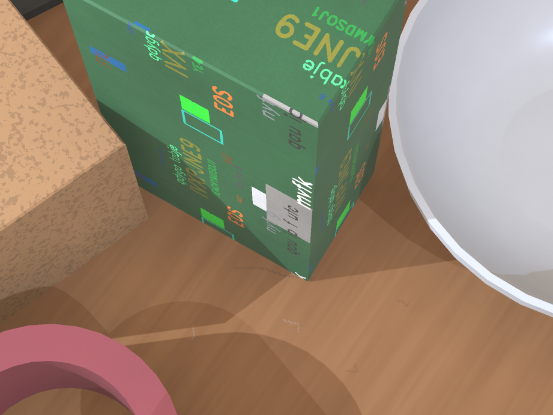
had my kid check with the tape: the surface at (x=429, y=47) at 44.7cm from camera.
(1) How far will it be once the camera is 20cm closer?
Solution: 24.7cm
